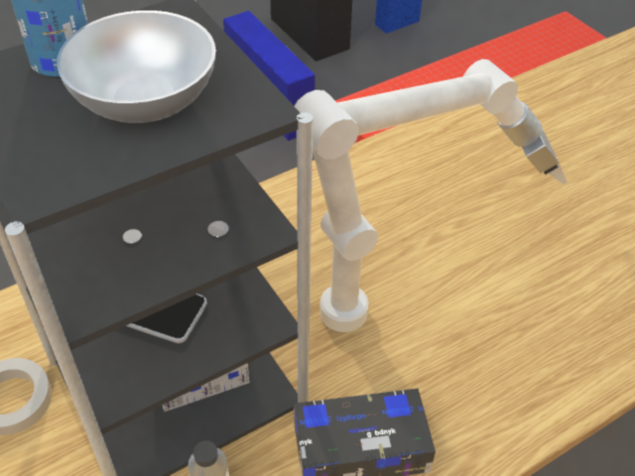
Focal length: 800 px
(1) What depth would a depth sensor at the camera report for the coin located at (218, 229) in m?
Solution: 0.912
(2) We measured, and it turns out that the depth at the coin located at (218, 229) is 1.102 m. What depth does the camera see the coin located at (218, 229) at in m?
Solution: 1.102
